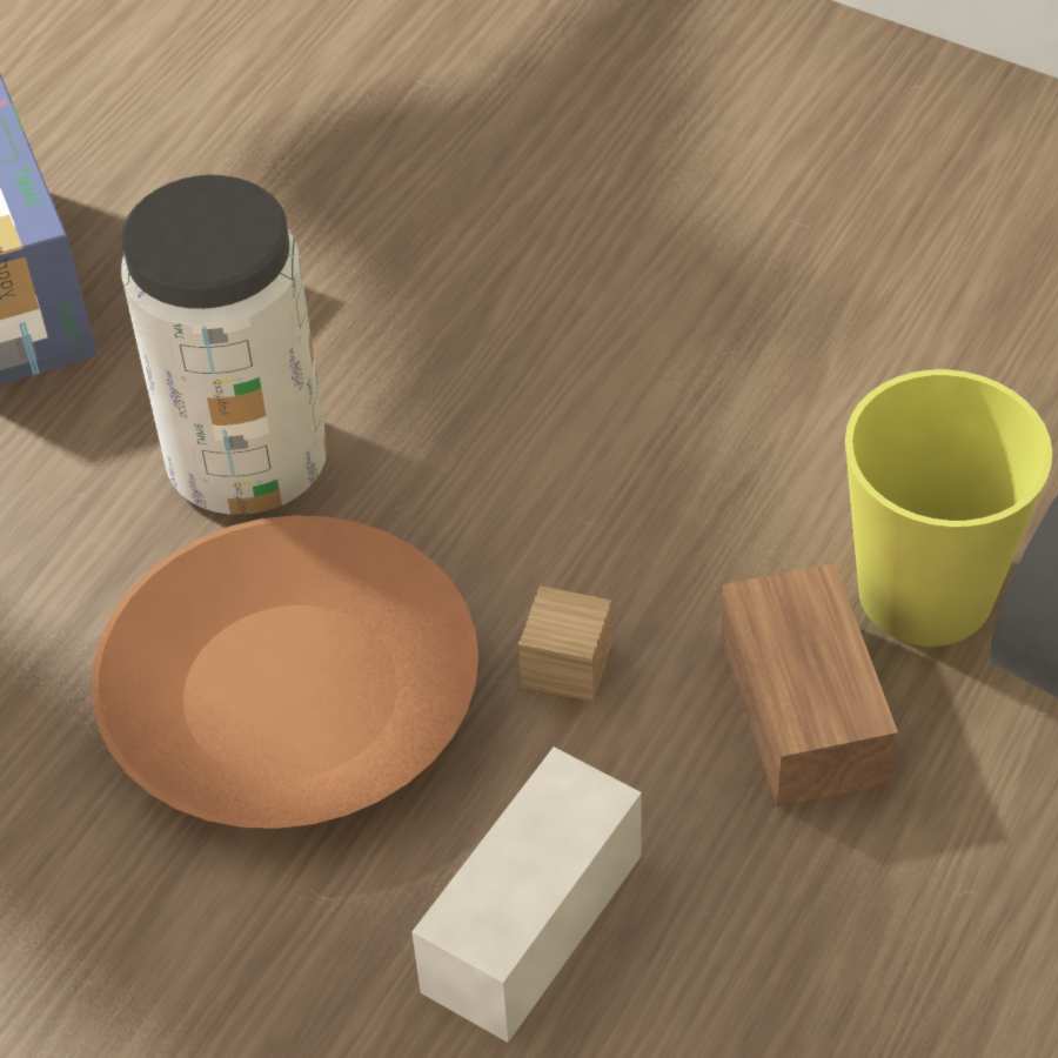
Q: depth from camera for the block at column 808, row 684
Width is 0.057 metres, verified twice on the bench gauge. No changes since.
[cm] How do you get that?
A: Real span ≈ 5.7 cm, as given
Edge pixels: (743, 704), (871, 662)
Span in pixels = √((871 - 743)² + (704 - 662)²) = 135 px
Focal length ≈ 2430 px
Distance from the camera = focal length × real span / span in pixels = 2430 × 5.7 / 135 = 102.6 cm
